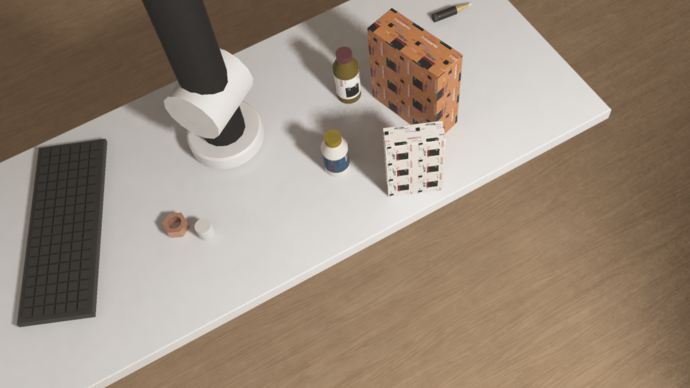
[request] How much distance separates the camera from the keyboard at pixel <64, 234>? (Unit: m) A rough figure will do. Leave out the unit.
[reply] 1.3
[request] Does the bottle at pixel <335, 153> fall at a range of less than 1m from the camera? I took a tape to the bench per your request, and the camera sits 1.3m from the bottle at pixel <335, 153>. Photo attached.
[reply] nope
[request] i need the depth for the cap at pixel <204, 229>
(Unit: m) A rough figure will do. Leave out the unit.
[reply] 1.3
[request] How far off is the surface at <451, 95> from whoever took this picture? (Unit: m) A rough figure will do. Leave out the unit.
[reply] 1.3
